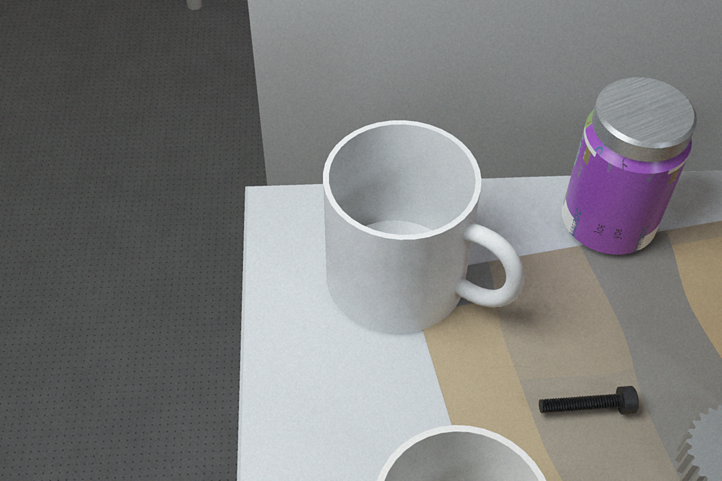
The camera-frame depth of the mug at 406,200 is 58.1 centimeters.
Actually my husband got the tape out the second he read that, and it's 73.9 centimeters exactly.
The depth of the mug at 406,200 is 73.9 centimeters.
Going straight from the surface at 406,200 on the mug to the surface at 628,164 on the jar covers 17.1 centimeters.
